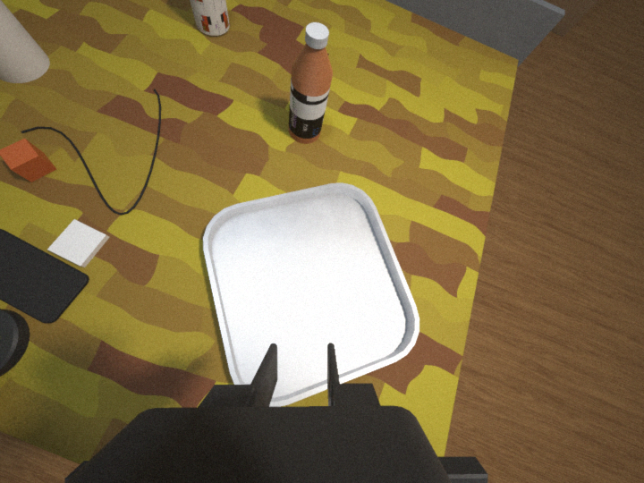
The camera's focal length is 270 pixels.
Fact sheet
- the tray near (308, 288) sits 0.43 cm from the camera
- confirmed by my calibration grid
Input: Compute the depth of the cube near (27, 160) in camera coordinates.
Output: 0.395 m.
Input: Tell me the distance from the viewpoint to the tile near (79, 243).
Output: 0.396 m.
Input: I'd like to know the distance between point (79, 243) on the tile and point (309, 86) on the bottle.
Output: 0.404 m.
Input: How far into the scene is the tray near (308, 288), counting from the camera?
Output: It looks closer to 0.432 m, so I'd double-check that 0.43 cm.
